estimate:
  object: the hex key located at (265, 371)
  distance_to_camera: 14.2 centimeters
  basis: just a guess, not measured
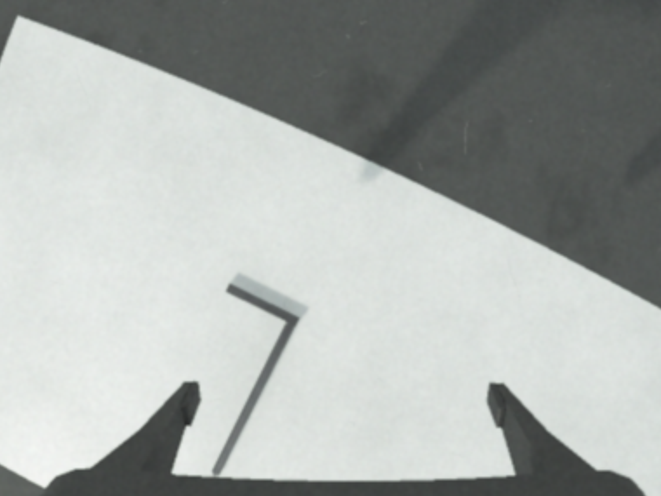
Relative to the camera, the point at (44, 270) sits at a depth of 22.3 centimeters.
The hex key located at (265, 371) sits 22.6 centimeters from the camera.
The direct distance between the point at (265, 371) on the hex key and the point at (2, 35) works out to 17.9 centimeters.
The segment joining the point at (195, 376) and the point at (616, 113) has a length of 20.3 centimeters.
